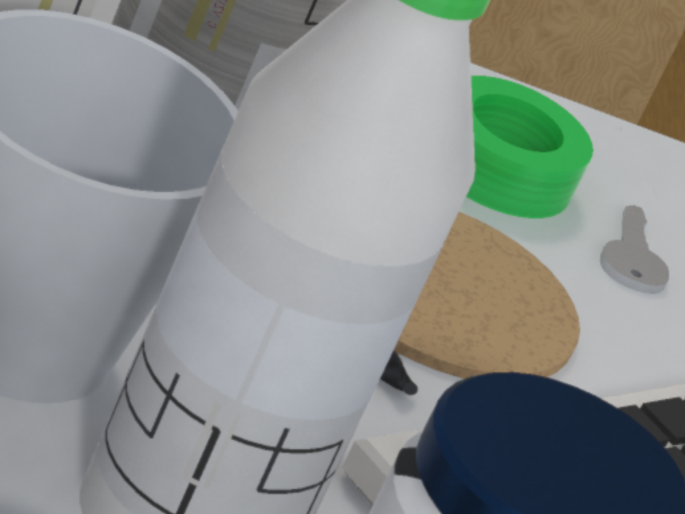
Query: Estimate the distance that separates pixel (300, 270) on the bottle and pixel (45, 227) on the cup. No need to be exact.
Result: 9 centimeters
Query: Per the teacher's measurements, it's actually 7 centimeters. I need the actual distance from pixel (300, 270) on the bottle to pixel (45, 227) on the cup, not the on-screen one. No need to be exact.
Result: 7 centimeters
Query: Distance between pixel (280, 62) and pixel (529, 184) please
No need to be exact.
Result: 23 centimeters
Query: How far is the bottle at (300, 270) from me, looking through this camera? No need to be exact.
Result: 65 centimeters
